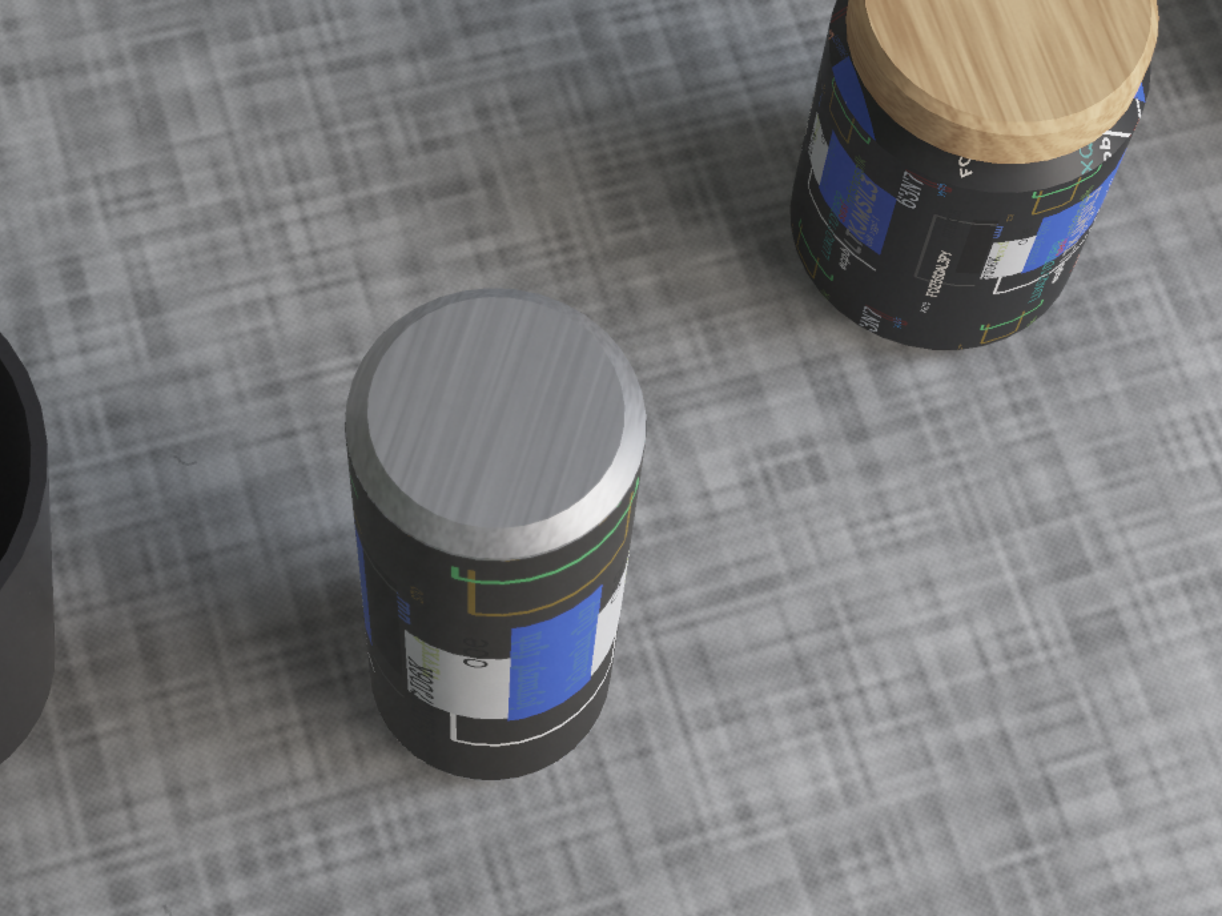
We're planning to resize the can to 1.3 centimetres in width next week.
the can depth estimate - 44 centimetres
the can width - 5 centimetres
